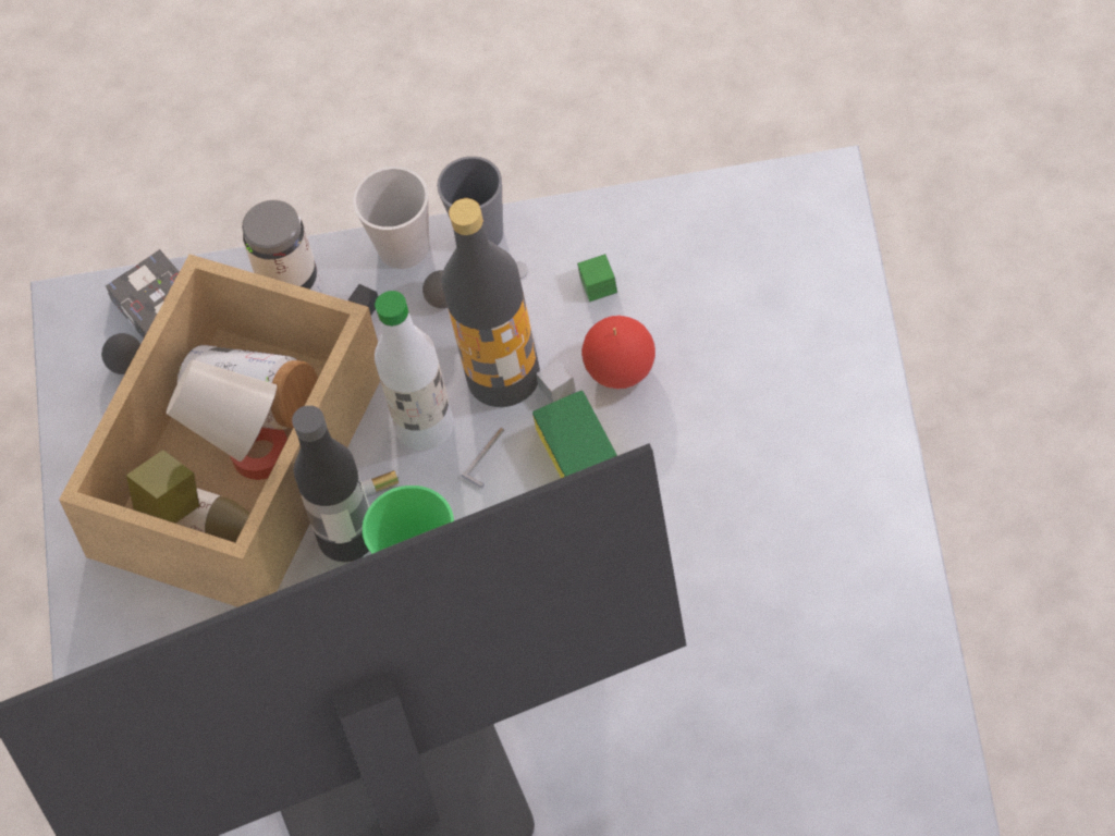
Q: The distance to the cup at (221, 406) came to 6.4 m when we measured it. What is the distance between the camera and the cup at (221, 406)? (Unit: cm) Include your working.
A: Depth ≈ 640.0 cm, as given
Answer: 640.0 cm
